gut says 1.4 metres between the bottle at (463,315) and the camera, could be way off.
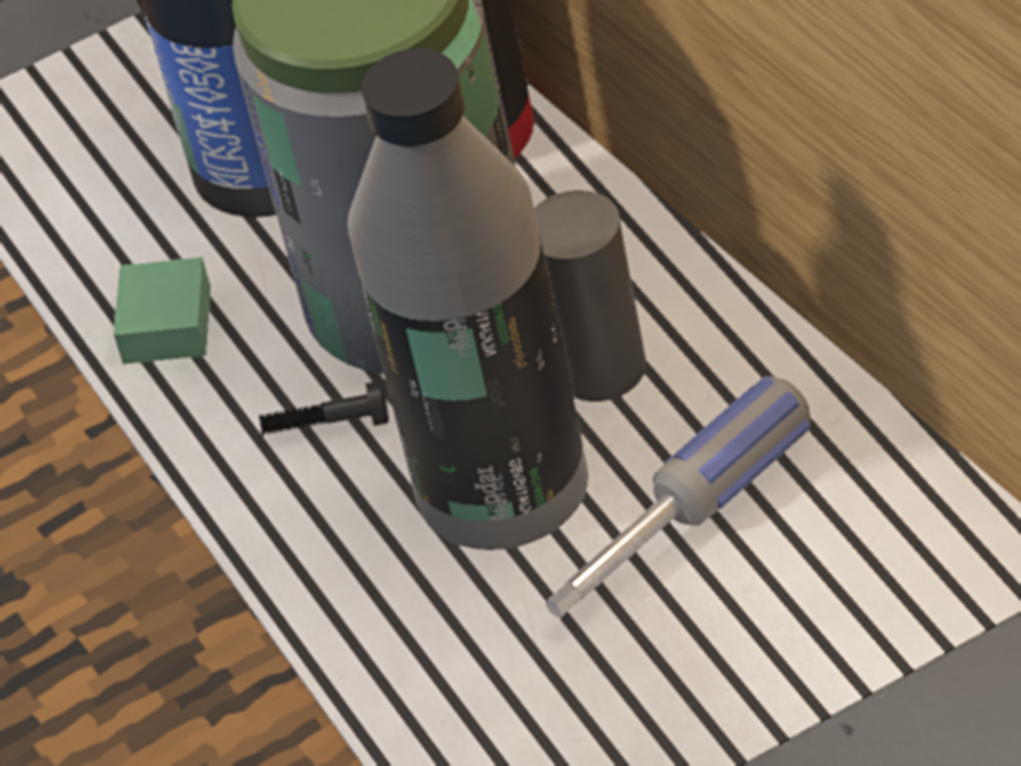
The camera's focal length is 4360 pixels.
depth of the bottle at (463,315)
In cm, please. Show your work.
Physical size ≈ 5.8 cm
Endpoints: (370, 317), (548, 279)
Size in the image = √((548 - 370)² + (317 - 279)²) = 182 px
Distance = focal length × physical size / size in the image = 4360 × 5.8 / 182 = 138.9 cm
